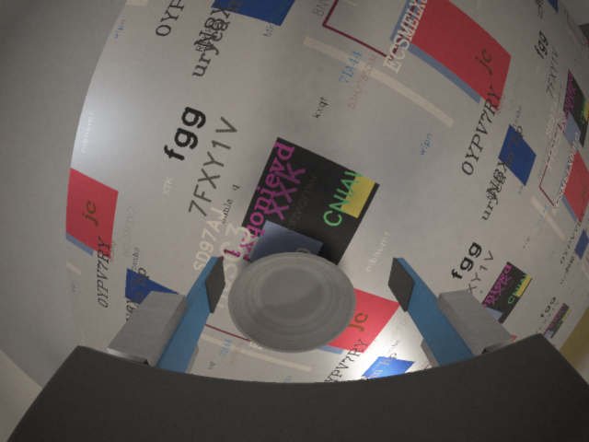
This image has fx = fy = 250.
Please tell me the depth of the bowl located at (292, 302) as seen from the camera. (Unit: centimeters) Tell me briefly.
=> Close to 20.2 cm.
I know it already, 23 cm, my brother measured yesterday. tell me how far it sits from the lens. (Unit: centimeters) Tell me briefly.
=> Depth: 23 cm.
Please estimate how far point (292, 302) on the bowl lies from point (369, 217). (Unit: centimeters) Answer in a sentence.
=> I get 10.6 cm.
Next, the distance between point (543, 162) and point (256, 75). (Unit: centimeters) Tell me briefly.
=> Straight line: 34.1 cm.
